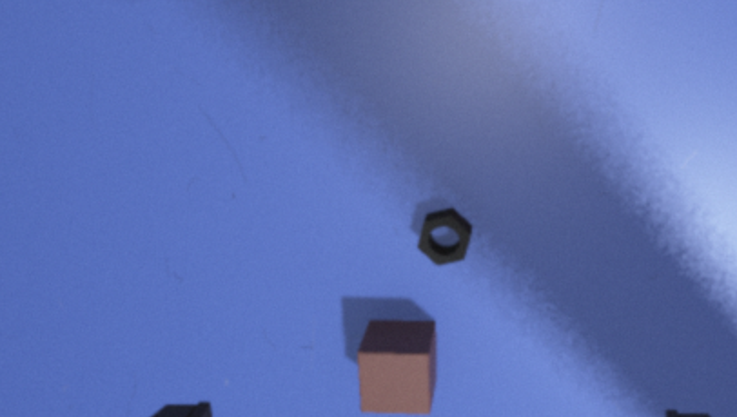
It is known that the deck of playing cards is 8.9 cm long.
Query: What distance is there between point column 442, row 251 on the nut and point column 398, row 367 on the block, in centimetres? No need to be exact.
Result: Approx. 5 cm.
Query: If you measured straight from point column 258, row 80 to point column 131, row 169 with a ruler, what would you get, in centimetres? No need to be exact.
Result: Approx. 7 cm.
